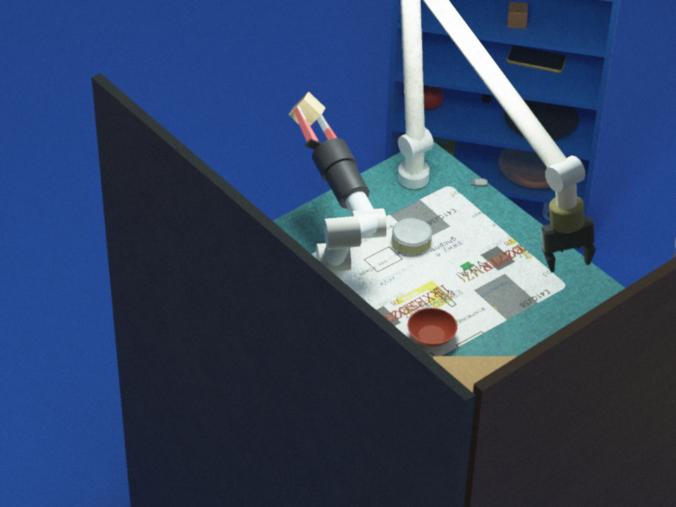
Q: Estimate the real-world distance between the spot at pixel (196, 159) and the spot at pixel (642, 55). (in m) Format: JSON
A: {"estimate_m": 3.03}
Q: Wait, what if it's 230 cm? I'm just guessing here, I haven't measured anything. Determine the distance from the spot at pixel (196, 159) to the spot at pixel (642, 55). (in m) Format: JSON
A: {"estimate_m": 3.03}
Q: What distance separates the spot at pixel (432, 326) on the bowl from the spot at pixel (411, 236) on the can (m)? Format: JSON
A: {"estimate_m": 0.24}
